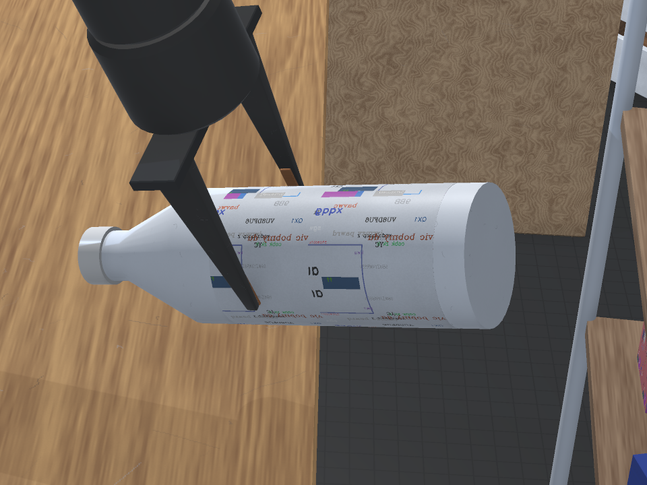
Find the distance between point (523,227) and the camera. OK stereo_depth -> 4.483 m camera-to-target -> 4.483 m
